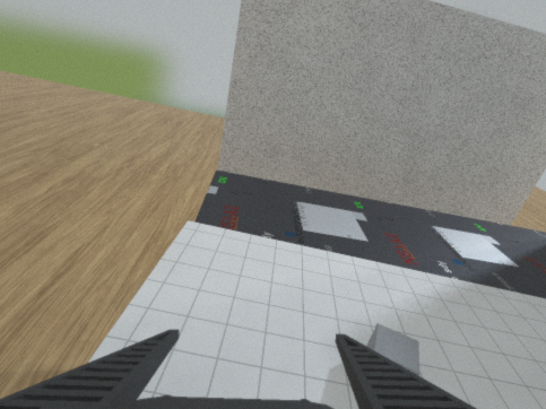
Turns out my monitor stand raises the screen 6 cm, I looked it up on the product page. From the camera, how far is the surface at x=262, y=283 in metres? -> 0.284
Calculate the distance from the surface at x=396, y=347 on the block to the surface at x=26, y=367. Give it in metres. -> 1.08
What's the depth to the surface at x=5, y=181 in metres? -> 1.73
